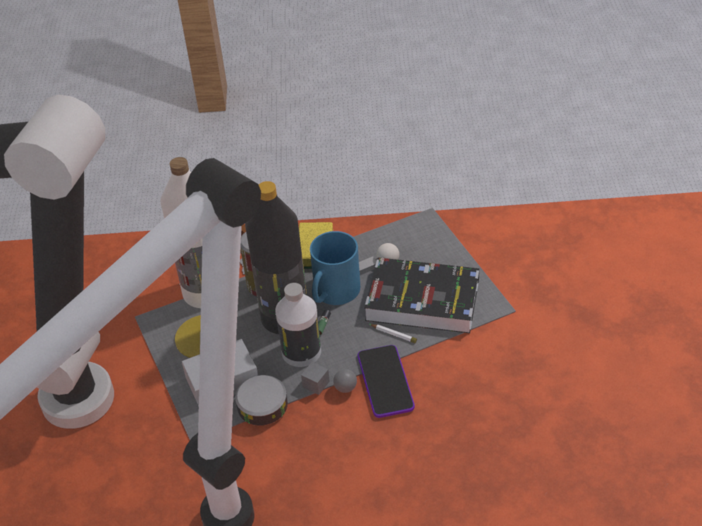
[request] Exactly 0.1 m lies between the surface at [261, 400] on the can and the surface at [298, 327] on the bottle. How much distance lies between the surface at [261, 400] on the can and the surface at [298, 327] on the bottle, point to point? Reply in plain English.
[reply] Measured point to point, the surface at [261, 400] on the can and the surface at [298, 327] on the bottle are 0.1 m apart.
